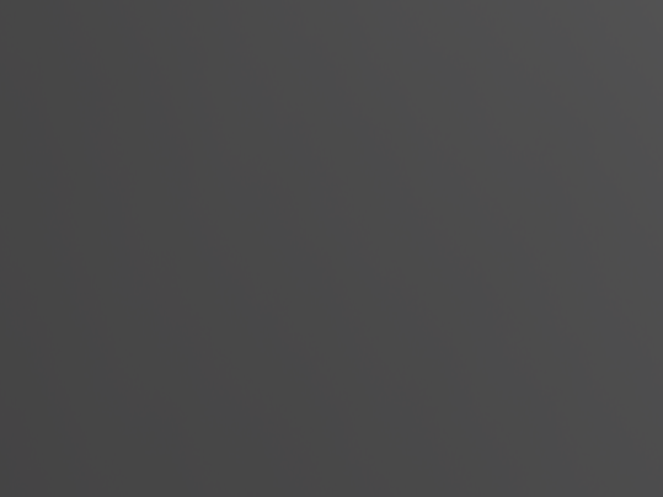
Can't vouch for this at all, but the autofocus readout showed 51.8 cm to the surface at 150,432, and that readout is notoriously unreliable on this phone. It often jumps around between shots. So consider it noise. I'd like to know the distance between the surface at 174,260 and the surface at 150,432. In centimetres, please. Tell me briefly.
Around 3.1 cm.
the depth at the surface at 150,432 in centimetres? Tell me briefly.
I'd estimate 75.4 cm.
